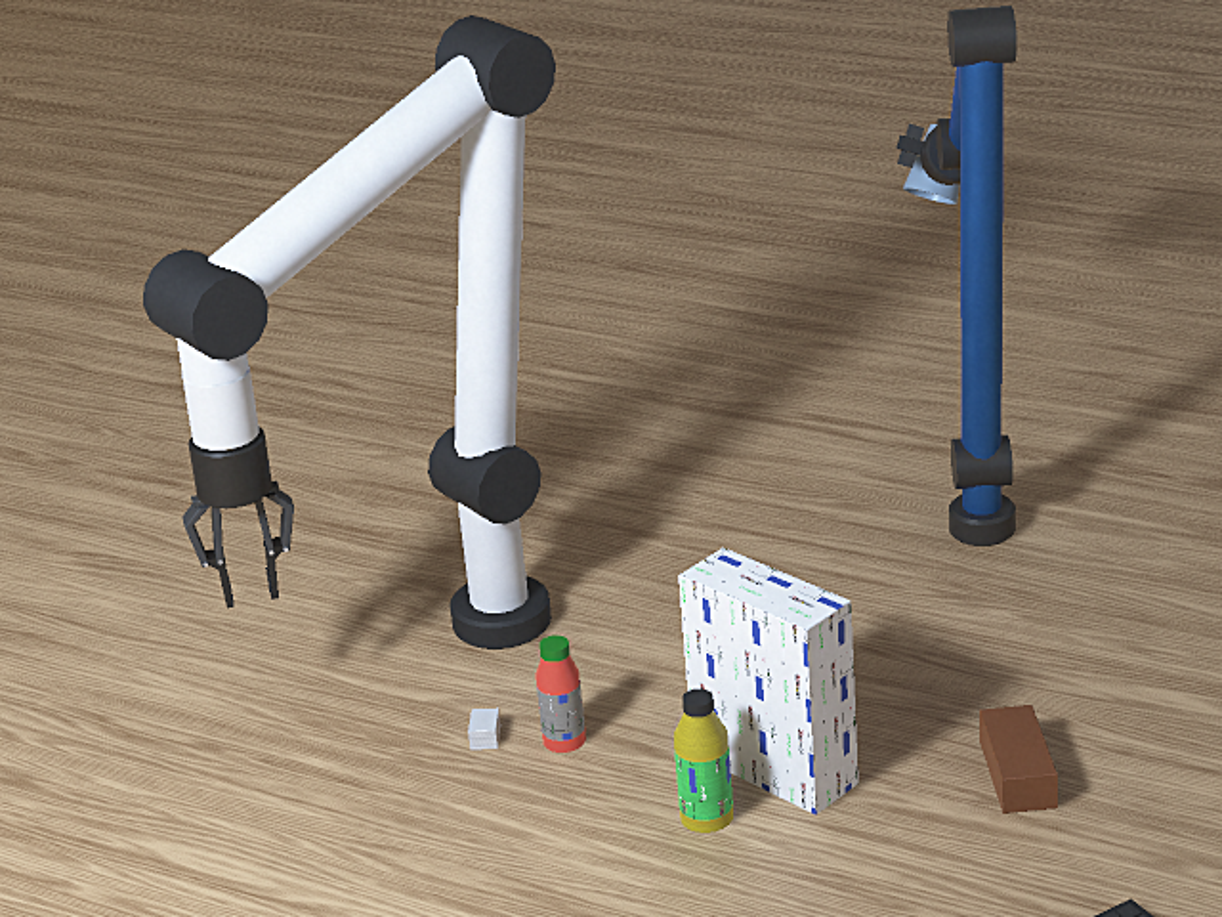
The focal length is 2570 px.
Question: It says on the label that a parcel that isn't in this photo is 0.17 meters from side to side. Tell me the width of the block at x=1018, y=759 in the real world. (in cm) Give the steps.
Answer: Depth ≈ 250.1 cm
Edge pixels: (990, 767), (1046, 749)
Size in pixels = √((1046 - 990)² + (767 - 749)²) = 59 px
Real size = depth · size in pixels / focal length = 250.1 · 59 / 2570 = 5.7 cm
